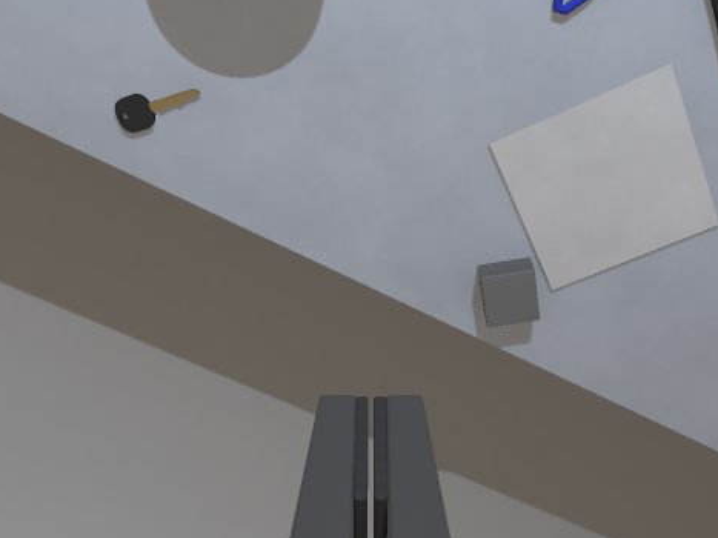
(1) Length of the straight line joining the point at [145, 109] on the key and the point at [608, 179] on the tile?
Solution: Around 26.9 cm
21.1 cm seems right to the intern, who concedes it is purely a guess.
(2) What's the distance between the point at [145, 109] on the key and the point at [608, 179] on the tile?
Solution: Around 26.9 cm
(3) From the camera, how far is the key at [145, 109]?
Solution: Around 43.2 cm
